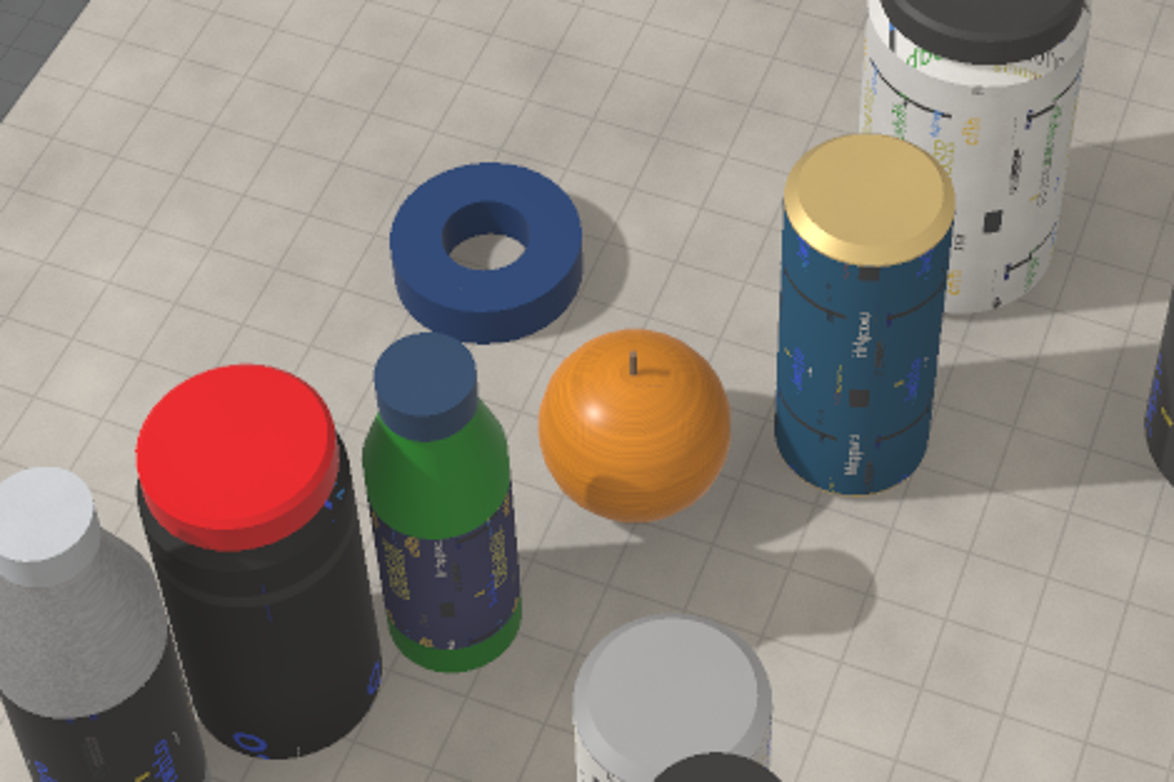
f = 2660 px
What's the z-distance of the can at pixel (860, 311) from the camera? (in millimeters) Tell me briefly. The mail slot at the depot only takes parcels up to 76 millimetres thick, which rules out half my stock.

821 millimetres from the camera.

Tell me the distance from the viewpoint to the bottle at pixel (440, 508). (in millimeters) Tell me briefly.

It's about 788 millimetres away.

